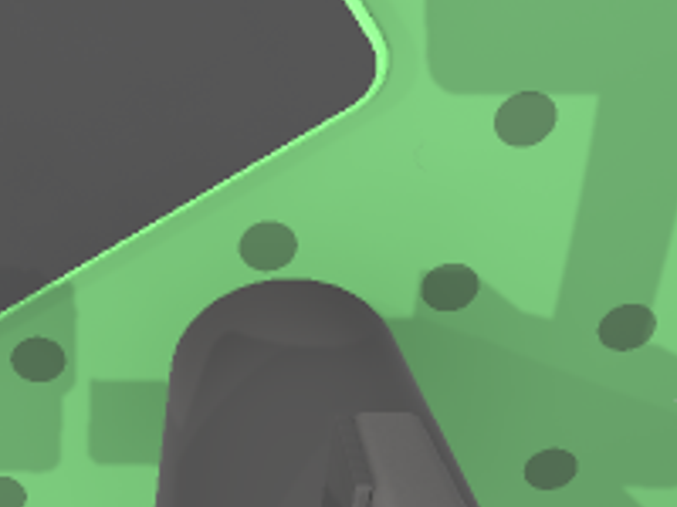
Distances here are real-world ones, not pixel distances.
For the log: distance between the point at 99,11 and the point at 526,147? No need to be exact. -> Roughly 3 inches.
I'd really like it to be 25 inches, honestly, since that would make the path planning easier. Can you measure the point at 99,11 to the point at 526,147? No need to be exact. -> Roughly 3 inches.
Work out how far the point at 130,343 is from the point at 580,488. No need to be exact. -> Roughly 4 inches.
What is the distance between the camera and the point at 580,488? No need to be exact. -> Roughly 12 inches.
